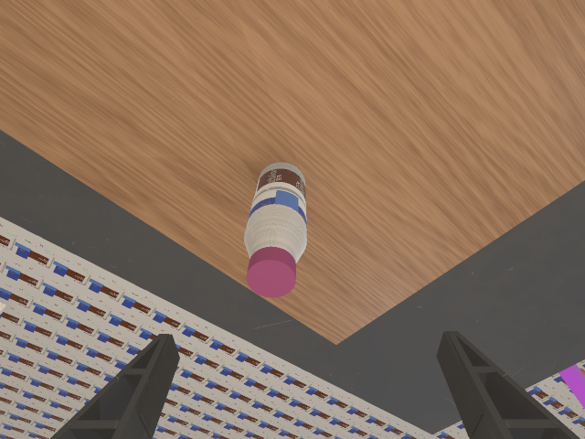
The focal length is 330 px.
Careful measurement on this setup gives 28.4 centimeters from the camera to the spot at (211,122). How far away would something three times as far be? 85.2 centimeters
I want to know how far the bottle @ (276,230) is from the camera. Approximately 21.5 centimeters
